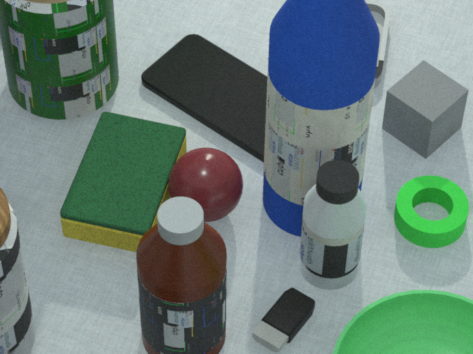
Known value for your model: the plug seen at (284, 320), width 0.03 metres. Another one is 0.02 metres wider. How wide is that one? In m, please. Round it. It works out to 0.05 metres.
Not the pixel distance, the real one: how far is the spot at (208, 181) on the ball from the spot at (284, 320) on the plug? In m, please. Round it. I get 0.13 metres.
